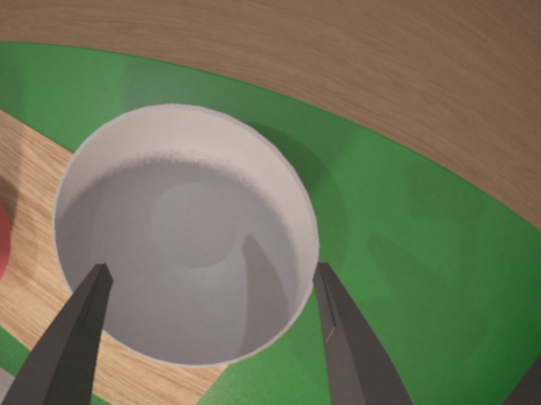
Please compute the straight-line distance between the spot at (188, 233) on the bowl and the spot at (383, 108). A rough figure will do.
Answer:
1.01 m
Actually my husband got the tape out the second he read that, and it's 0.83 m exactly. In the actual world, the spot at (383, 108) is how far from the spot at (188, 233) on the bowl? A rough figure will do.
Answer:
0.83 m
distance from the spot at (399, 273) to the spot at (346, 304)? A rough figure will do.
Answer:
0.16 m
